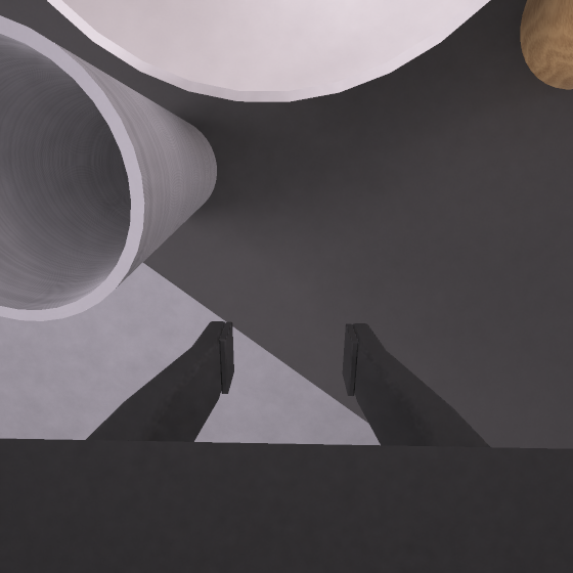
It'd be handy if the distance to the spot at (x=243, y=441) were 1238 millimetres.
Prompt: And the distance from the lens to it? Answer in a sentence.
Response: Relative to the camera, the spot at (x=243, y=441) sits at a depth of 1042 millimetres.

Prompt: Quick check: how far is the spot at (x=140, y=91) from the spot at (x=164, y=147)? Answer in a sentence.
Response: Taking depth into account, the spot at (x=140, y=91) and the spot at (x=164, y=147) are 97 millimetres apart.

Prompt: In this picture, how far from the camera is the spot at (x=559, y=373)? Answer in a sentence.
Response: The range from the camera to the spot at (x=559, y=373) is 208 millimetres.

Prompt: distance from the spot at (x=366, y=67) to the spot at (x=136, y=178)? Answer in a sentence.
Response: The 3D distance between the spot at (x=366, y=67) and the spot at (x=136, y=178) comes to 80 millimetres.

